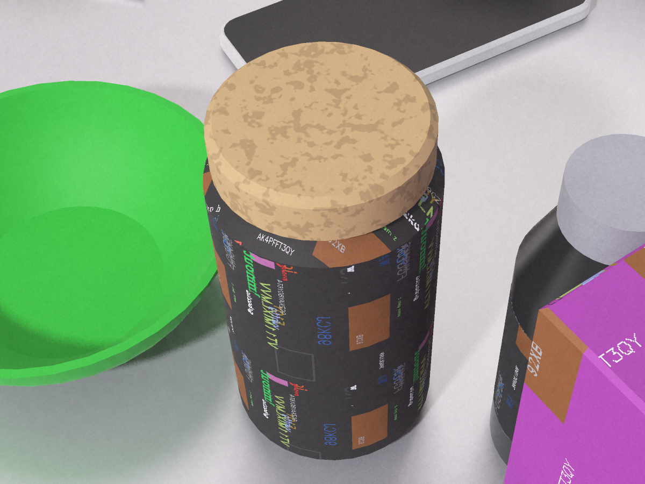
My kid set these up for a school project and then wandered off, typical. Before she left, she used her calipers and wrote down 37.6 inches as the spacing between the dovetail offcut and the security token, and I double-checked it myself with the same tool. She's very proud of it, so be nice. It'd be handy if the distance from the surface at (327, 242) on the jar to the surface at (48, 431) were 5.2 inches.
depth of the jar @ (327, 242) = 10 inches
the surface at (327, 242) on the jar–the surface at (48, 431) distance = 5.4 inches
